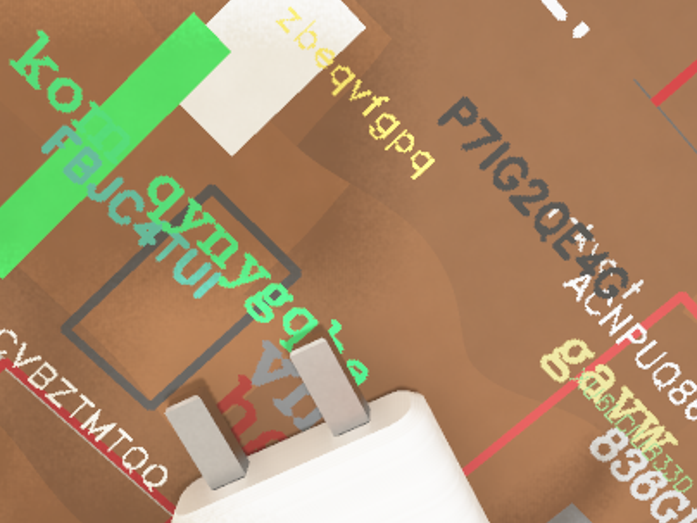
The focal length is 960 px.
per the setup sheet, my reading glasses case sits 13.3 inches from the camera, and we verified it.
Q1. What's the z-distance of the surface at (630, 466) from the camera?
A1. Roughly 6.3 inches

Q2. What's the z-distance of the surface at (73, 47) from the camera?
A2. Roughly 5.7 inches

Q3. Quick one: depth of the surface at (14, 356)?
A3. Roughly 6.3 inches

